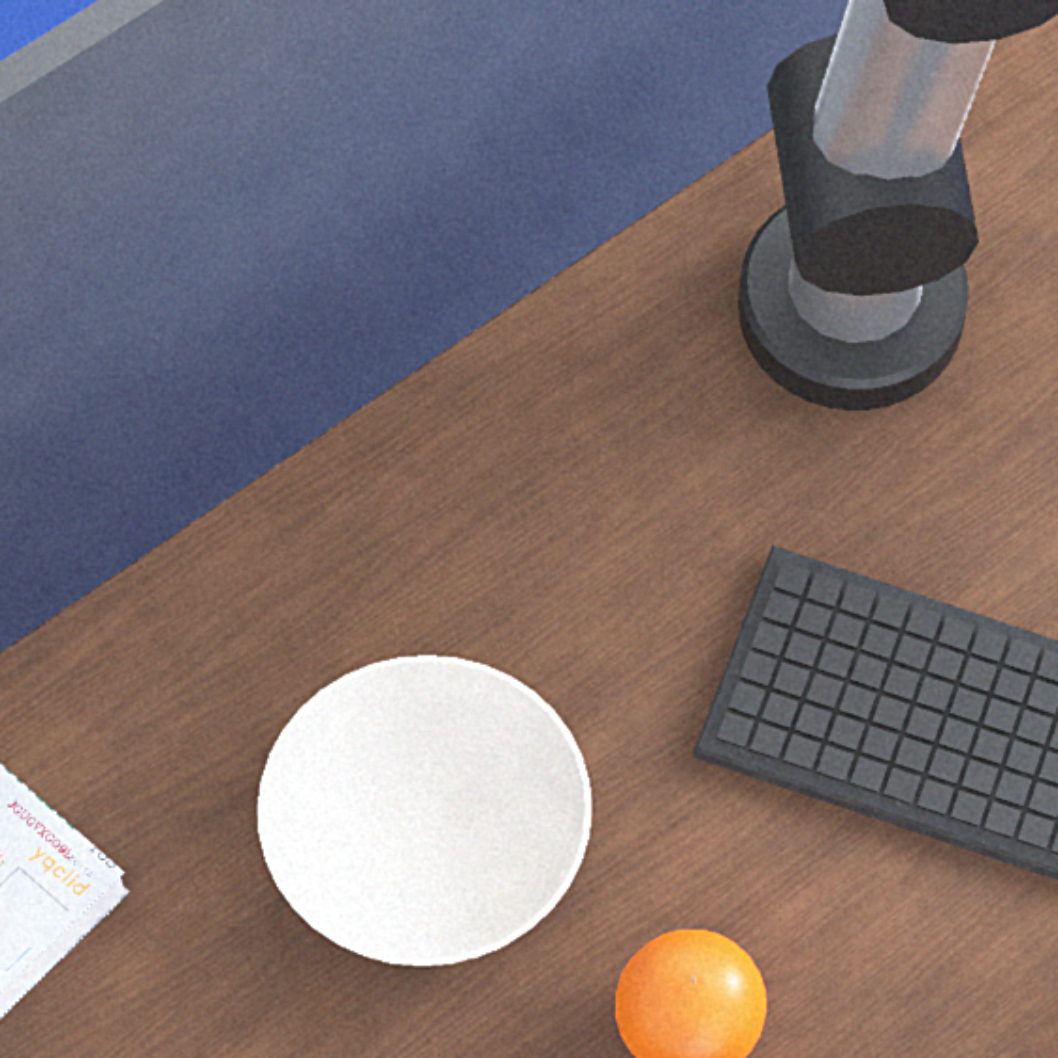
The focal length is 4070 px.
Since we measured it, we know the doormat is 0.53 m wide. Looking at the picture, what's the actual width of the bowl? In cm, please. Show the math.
Depth ~ 213.2 cm
Endpoints: (310, 924), (538, 696)
Span in pixels = sqrt((538 - 310)**2 + (924 - 696)**2) = 322 px
Physical span = depth * span in pixels / focal length = 213.2 * 322 / 4070 = 16.9 cm
